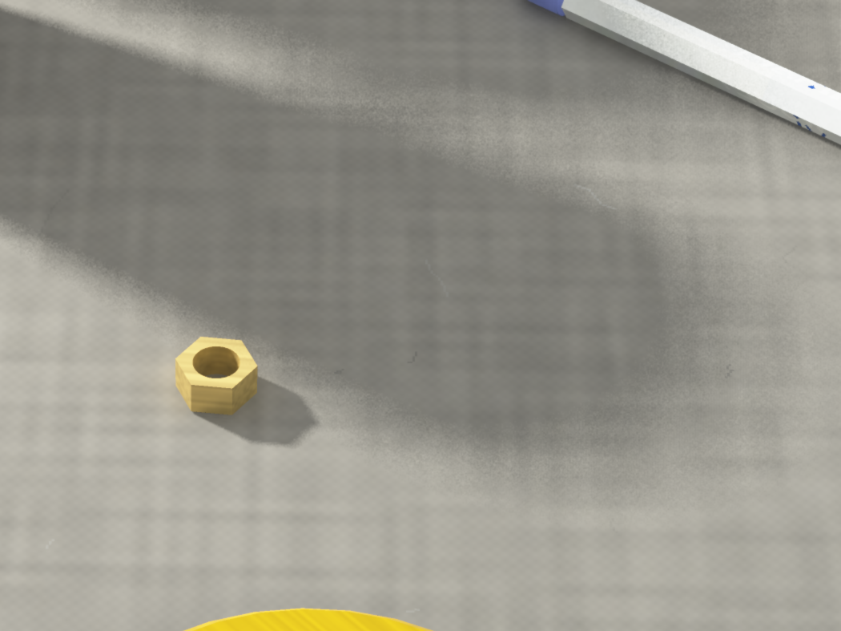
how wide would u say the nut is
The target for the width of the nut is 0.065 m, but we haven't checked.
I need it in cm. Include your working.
Distance ~ 62.3 cm
Edges: (175, 372), (256, 379)
Size in pixels = sqrt((256 - 175)**2 + (379 - 372)**2) = 81 px
Focal length ~ 3490 px
Real size = distance * size in pixels / focal length = 62.3 * 81 / 3490 = 1.4 cm
